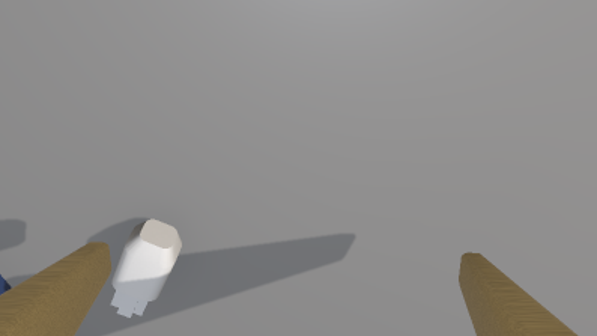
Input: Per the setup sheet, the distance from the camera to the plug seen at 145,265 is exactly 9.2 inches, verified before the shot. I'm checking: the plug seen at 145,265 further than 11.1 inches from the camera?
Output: No.
